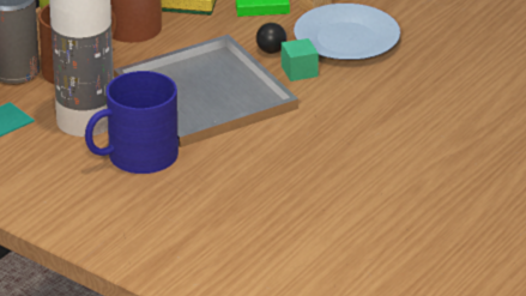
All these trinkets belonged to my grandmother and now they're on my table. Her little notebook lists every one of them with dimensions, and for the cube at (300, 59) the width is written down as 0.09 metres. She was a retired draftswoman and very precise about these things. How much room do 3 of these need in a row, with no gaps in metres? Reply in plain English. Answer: It works out to 0.27 m.
